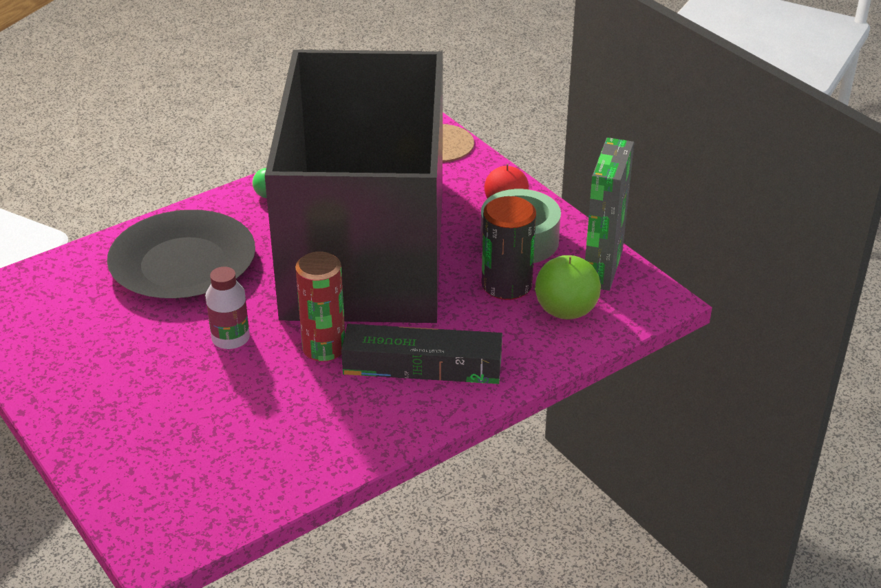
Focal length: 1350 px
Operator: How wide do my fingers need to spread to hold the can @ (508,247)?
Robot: 0.06 meters
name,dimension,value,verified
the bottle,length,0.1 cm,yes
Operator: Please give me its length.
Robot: I think there's been a mix-up: it looks like 0.1 meters, not 0.1 cm.
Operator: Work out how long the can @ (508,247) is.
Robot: 0.13 meters
